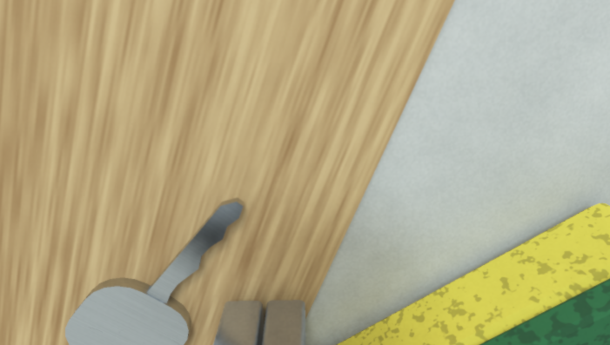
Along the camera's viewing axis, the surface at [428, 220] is 86 millimetres out.
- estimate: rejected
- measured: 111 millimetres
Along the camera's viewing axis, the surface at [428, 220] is 111 millimetres out.
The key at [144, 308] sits 108 millimetres from the camera.
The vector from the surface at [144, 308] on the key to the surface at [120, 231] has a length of 26 millimetres.
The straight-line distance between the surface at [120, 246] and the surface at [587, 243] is 138 millimetres.
